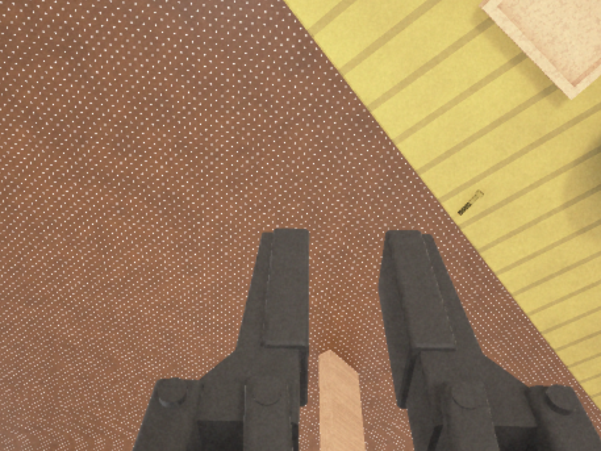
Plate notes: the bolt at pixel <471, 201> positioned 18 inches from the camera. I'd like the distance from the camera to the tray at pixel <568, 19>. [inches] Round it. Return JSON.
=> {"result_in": 14}
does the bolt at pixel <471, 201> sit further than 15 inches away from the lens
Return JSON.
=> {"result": true}
